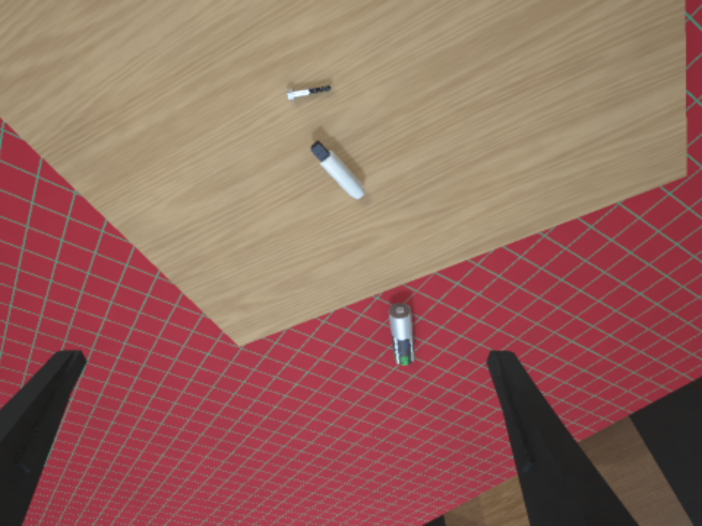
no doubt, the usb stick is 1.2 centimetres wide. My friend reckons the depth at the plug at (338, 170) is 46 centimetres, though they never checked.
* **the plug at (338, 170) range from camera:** 30.9 centimetres
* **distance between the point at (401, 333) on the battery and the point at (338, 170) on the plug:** 17.9 centimetres
